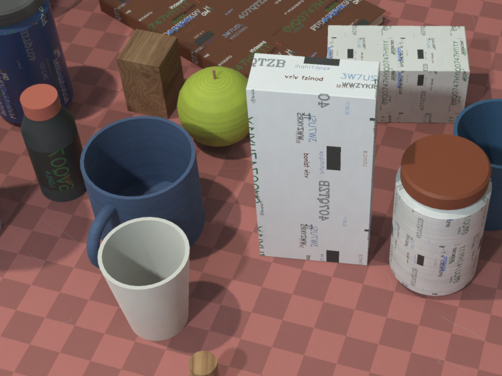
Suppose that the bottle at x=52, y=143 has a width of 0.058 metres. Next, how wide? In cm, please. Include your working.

Actual size = 5.8 cm (given)
No estimate is needed, so the answer is 5.8 cm.
